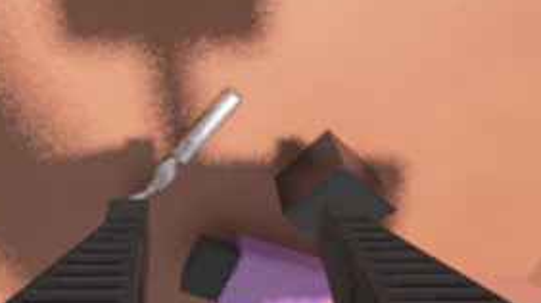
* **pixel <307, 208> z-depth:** 7.3 inches
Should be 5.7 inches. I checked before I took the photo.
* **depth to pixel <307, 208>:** 5.7 inches
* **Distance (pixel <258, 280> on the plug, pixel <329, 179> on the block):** 1.6 inches
